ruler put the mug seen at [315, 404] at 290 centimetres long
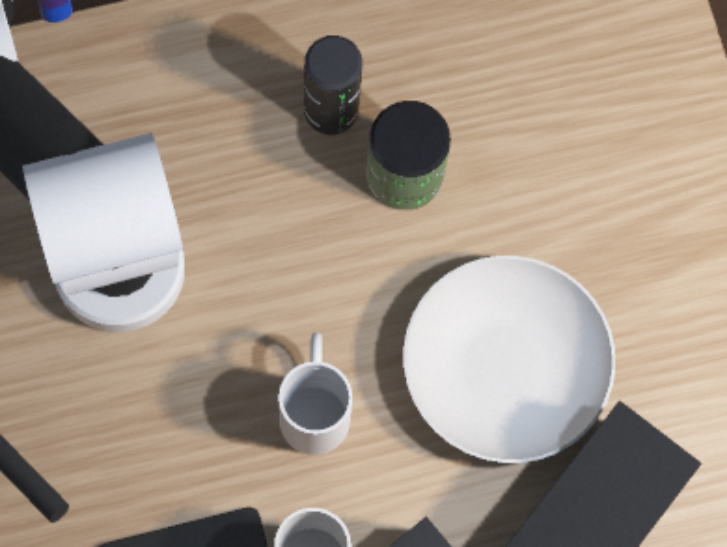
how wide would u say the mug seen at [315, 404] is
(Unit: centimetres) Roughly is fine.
7 centimetres.
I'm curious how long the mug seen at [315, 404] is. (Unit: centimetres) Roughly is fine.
I think there's been a mix-up: it looks like 11 centimetres, not 290 centimetres.
